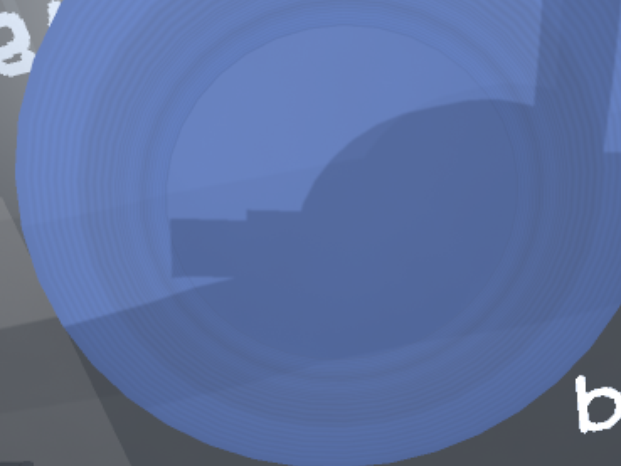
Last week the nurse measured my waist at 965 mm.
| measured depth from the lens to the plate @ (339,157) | 211 mm |
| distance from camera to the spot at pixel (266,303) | 231 mm |
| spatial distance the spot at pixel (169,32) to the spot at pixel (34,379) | 149 mm |
